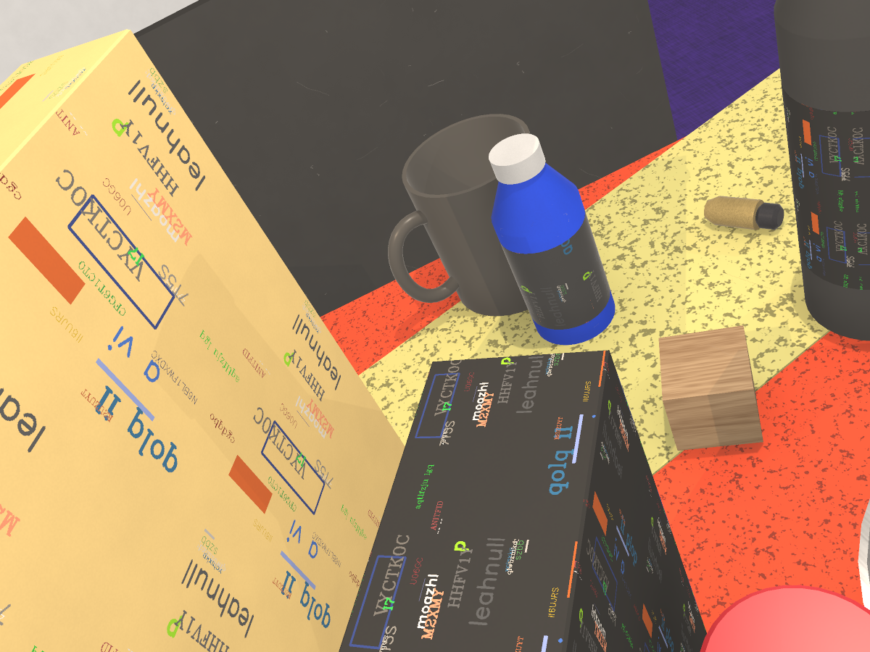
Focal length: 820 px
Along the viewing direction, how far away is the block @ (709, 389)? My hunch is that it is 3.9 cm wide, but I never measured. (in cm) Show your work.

Physical size ≈ 4.5 cm
Endpoints: (662, 397), (753, 383)
Apparent size = √((753 - 662)² + (397 - 383)²) = 92 px
Depth = focal length × physical size / apparent size = 820 × 4.5 / 92 = 40.1 cm
